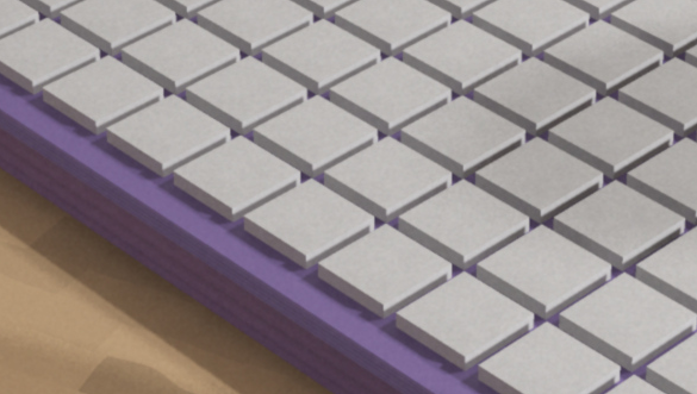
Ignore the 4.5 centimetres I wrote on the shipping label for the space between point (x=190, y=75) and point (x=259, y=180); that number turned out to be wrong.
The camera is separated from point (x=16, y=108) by 47.8 centimetres.
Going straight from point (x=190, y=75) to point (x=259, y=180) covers 3.7 centimetres.
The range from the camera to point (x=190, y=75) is 48.1 centimetres.
